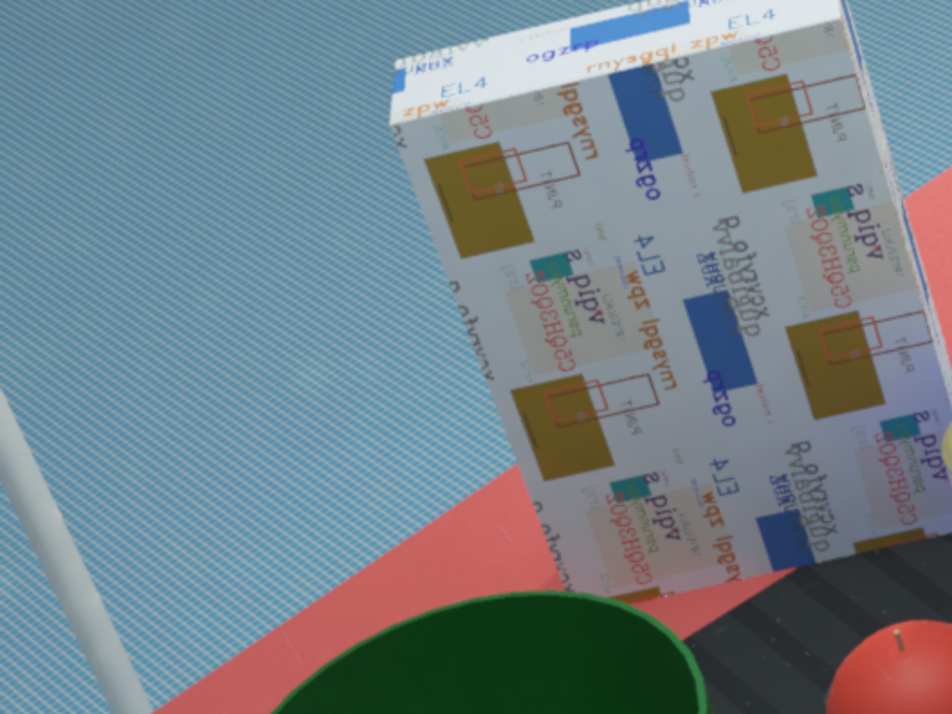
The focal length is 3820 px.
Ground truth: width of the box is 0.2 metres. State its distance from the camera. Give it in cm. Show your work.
Actual span ≈ 20.0 cm, as given
Edges: (476, 352), (912, 229)
Span in the image = sqrt((912 - 476)^2 + (352 - 229)^2) = 453 px
Depth = focal length * actual span / span in the image = 3820 * 20.0 / 453 = 168.7 cm
